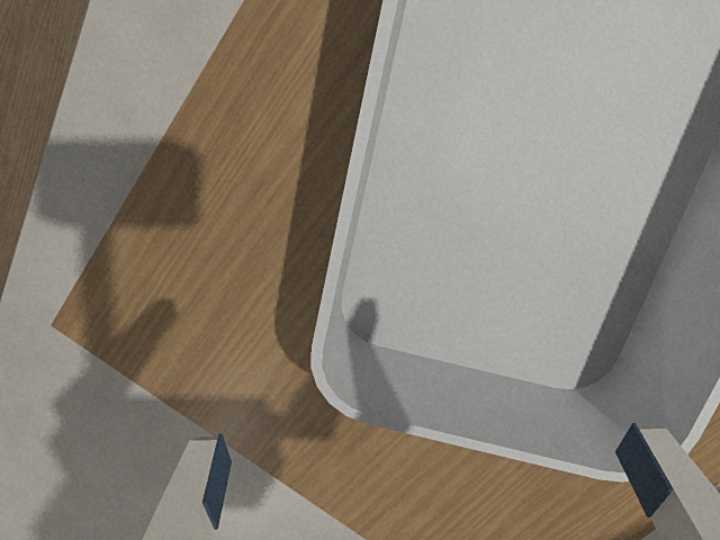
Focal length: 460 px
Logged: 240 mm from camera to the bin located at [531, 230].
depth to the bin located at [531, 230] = 240 mm
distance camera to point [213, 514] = 89 mm
